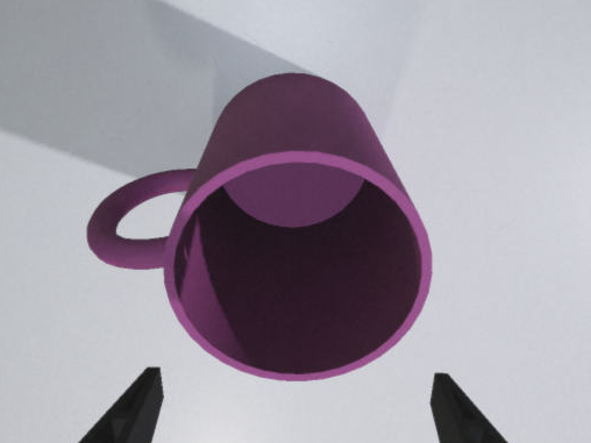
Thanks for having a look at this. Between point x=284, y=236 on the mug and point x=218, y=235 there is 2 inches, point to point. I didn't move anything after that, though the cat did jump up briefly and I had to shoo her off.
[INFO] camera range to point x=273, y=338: 8 inches
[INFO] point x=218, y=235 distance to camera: 9.4 inches
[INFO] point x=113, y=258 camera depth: 7.3 inches
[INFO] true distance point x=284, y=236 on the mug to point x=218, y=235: 2 inches
